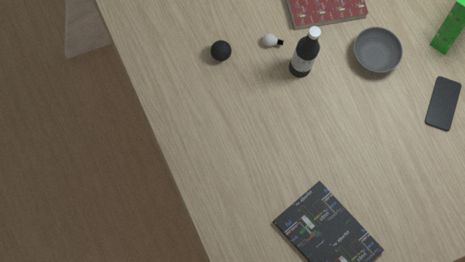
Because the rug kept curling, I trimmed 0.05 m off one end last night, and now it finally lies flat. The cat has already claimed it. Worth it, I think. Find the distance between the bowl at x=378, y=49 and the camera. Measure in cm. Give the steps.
Actual size ≈ 13.1 cm
Opposite edges: (354, 50), (402, 50)
Size in the image = 402 - 354 = 48 px
Focal length ≈ 1320 px
Depth = focal length · actual size / size in the image = 1320 · 13.1 / 48 = 360.2 cm
